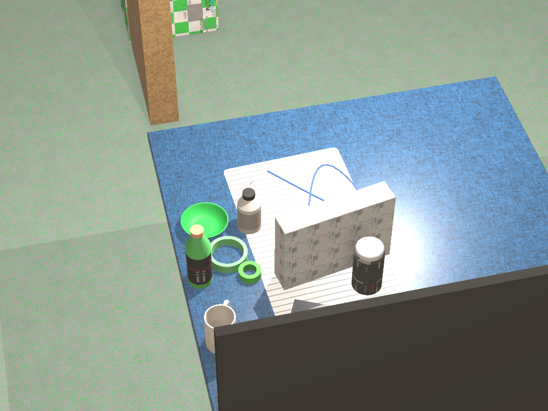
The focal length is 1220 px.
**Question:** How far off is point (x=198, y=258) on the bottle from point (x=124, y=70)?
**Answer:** around 2.04 meters

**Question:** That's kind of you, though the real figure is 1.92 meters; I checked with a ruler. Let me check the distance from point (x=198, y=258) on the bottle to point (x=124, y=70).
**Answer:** 1.92 meters

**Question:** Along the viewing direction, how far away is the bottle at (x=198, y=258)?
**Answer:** around 2.57 meters

